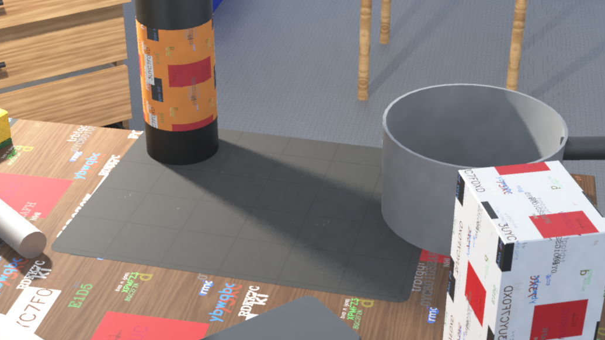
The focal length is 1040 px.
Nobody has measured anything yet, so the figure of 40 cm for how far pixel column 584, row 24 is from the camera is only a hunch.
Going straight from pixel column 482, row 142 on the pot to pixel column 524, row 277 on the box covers 42 cm.
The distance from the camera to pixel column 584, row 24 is 318 cm.
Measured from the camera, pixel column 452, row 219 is 92 cm away.
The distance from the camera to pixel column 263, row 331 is 83 cm.
